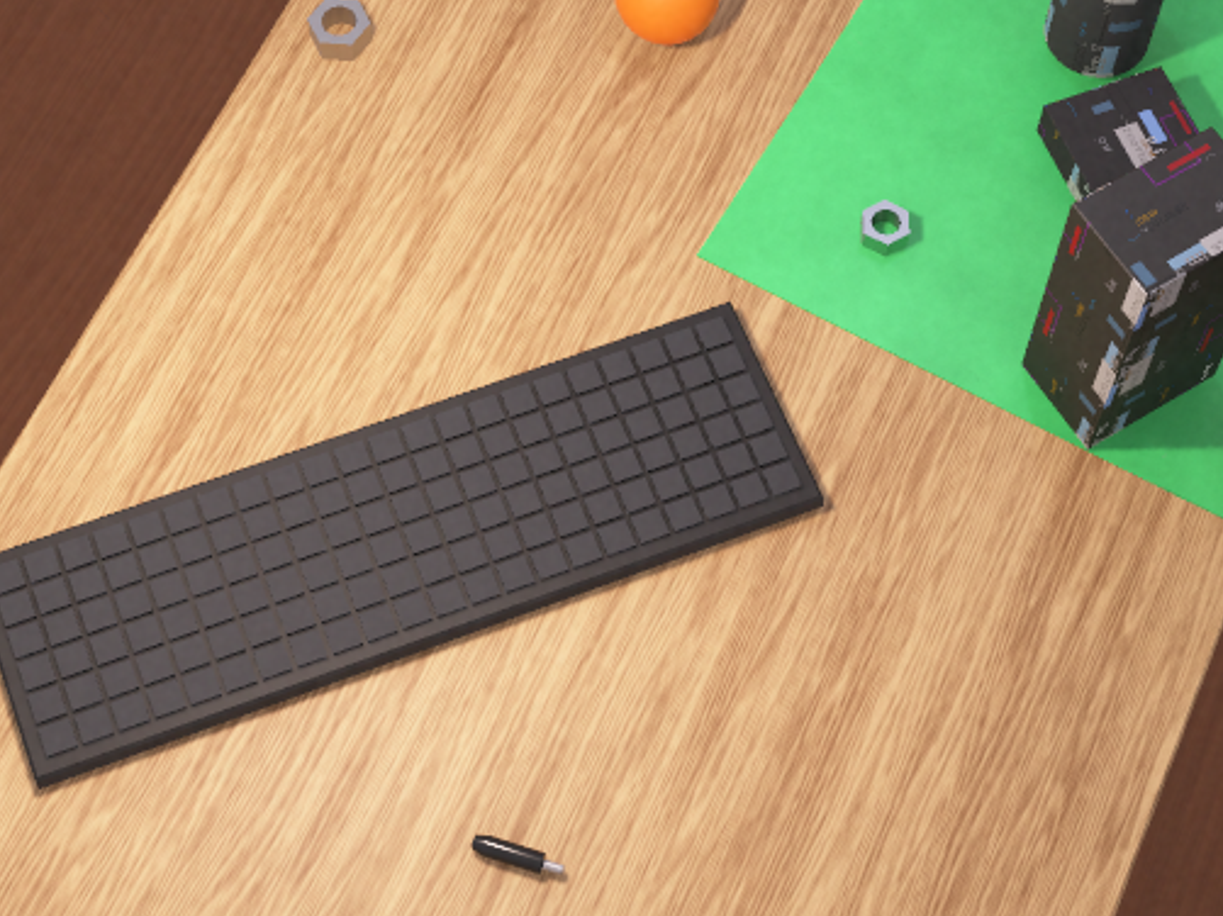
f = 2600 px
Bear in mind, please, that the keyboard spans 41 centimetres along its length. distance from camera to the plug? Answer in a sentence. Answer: That's 123 centimetres.
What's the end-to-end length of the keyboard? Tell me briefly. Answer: 41 centimetres.
